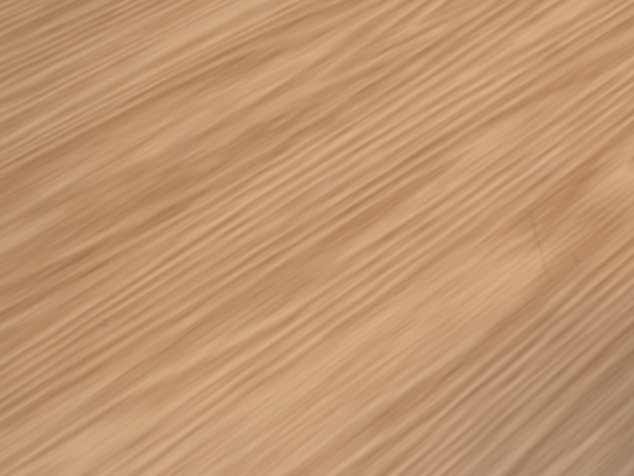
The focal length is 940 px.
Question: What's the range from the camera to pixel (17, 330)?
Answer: 24.2 cm

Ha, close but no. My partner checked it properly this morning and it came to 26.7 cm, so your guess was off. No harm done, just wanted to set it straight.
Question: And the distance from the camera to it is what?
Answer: 26.7 cm

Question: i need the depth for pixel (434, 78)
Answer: 31.7 cm

